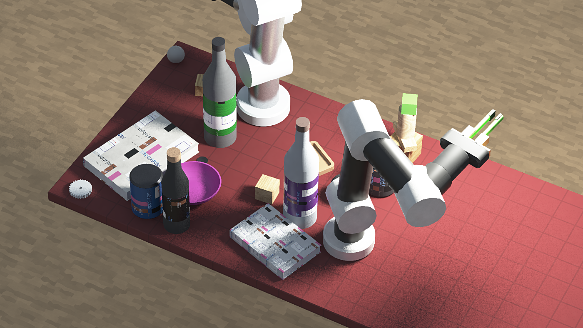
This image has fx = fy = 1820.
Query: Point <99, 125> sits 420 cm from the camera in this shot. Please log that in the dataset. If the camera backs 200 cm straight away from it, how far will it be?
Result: 620 cm
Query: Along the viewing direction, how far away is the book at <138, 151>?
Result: ~320 cm
